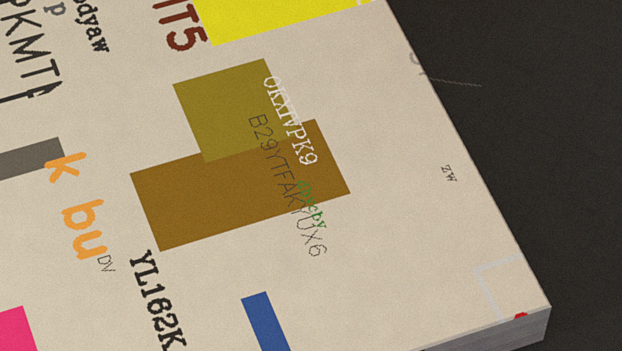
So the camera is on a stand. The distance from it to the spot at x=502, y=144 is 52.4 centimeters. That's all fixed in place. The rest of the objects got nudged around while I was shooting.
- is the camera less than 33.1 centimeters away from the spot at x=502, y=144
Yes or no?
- No.
